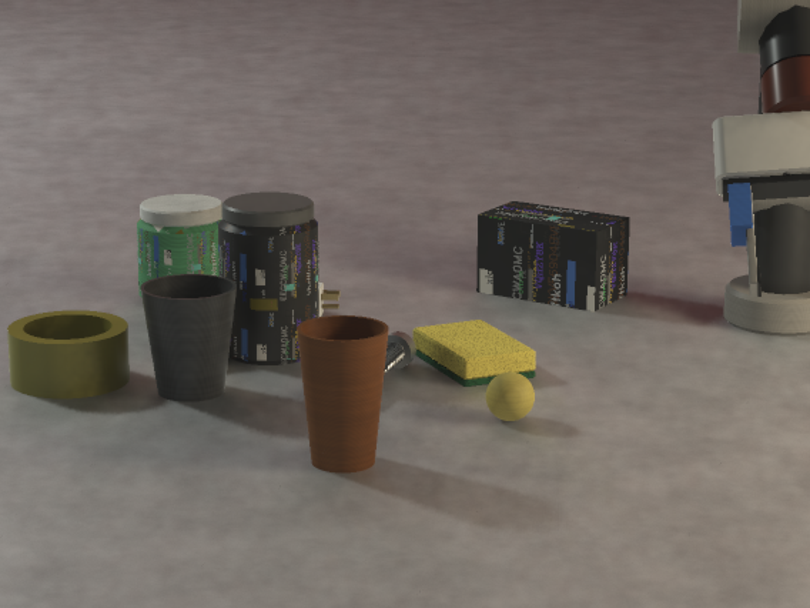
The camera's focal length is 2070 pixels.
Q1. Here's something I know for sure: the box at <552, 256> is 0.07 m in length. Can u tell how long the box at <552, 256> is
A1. 0.07 m

